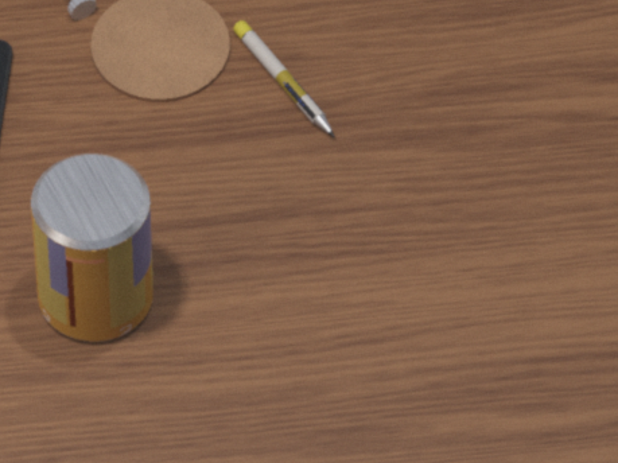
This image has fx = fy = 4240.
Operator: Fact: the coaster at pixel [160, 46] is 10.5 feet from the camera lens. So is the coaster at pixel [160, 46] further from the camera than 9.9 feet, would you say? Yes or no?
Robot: Yes
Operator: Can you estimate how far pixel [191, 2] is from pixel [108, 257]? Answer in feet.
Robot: 1.1
